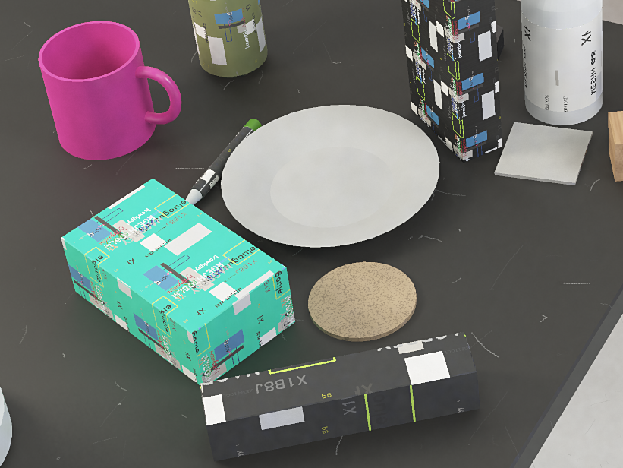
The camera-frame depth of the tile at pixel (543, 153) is 1.5 m.
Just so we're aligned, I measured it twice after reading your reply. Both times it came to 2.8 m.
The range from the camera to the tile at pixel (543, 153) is 2.8 m.
